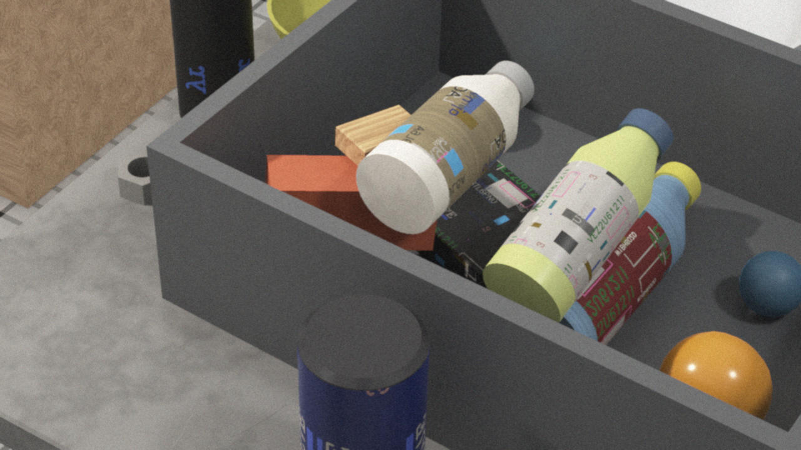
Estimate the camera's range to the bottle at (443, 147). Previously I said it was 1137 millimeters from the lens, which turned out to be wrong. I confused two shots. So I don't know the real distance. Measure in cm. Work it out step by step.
Actual size ≈ 5.2 cm
Edge pixels: (418, 109), (481, 175)
Size in pixels = √((481 − 418)² + (175 − 109)²) = 91 px
Focal length ≈ 1710 px
Depth = focal length × actual size / size in pixels = 1710 × 5.2 / 91 = 97.7 cm
